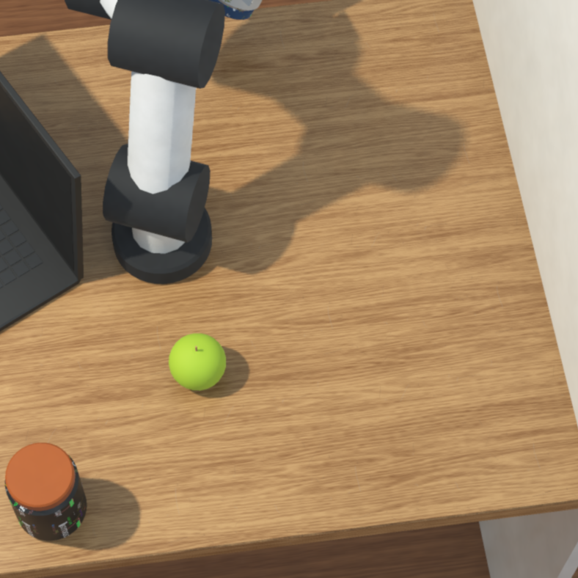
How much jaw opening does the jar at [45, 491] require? 0.08m.
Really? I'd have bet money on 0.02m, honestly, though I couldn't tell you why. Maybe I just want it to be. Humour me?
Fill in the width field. 0.08m.
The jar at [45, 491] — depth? 1.65m.
